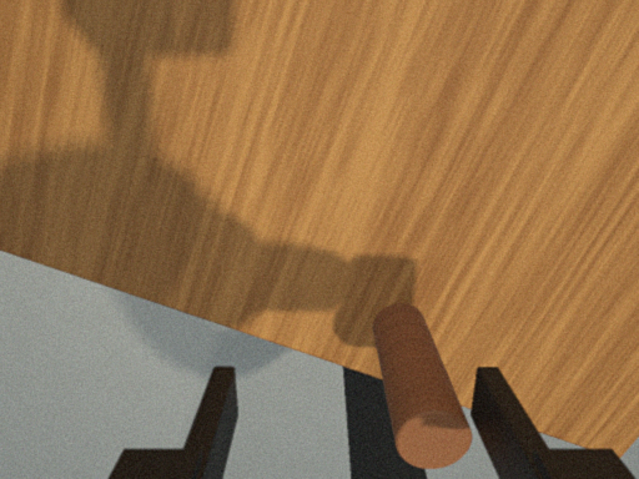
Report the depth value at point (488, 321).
about 18.7 centimeters
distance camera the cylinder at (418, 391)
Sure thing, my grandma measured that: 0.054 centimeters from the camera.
Roughly 13.4 centimeters. The 0.054 centimeters figure must have the wrong number or unit.
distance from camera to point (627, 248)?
about 17.5 centimeters
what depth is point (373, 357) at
about 19.4 centimeters
